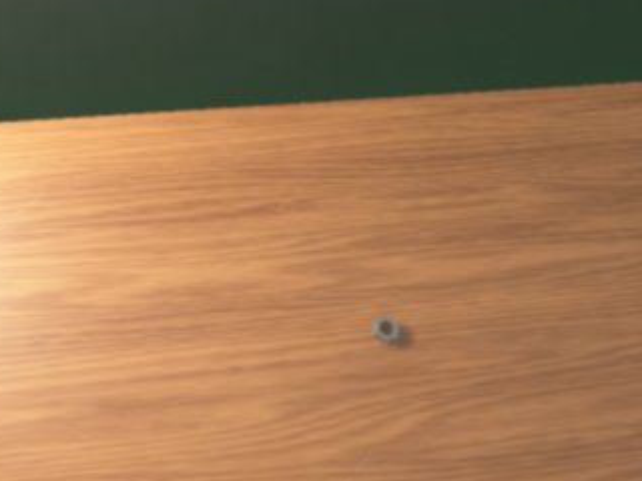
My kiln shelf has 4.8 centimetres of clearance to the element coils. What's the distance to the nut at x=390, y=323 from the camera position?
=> approximately 38 centimetres
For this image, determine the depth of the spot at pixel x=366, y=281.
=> approximately 39.3 centimetres
